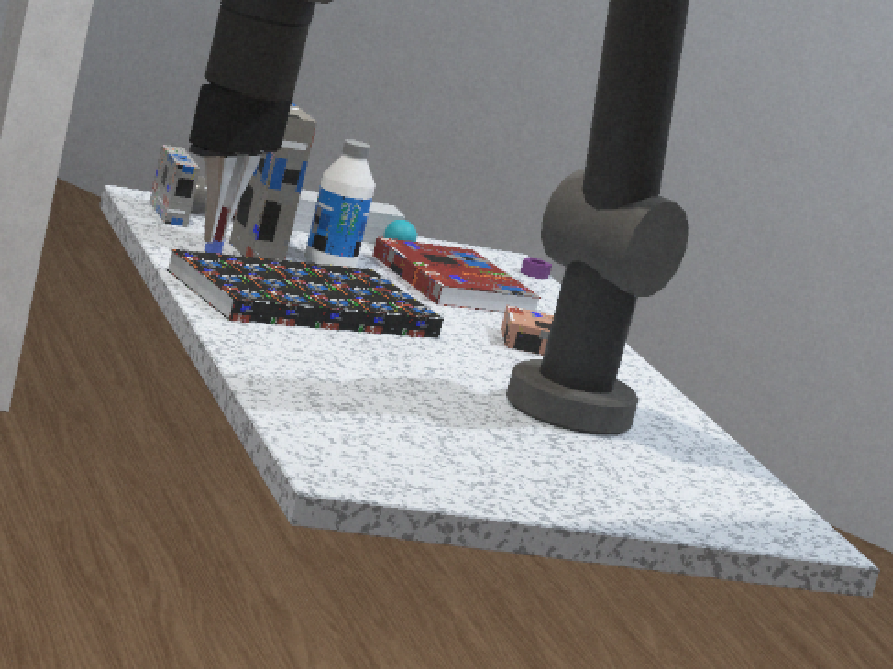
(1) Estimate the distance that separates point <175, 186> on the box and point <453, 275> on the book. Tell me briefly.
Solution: Close to 1.1 feet.
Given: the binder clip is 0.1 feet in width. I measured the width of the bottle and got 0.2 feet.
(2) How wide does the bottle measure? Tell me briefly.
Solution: 0.2 feet
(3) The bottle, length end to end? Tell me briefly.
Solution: It's 0.5 feet long.
